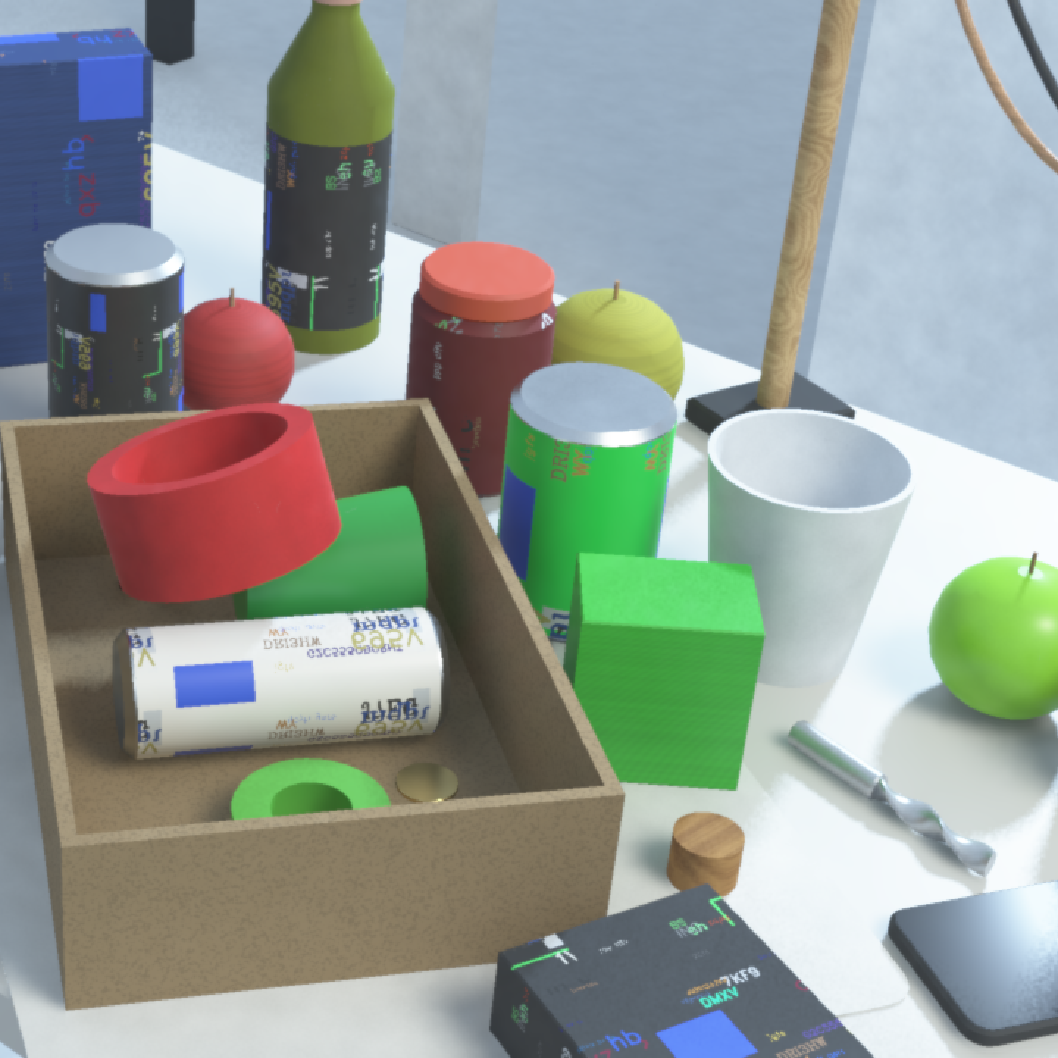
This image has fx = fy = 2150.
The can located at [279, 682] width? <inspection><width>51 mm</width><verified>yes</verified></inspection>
51 mm
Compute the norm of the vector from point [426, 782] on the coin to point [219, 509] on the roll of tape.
140 mm
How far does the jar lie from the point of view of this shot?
1028 mm
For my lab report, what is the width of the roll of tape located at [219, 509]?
94 mm
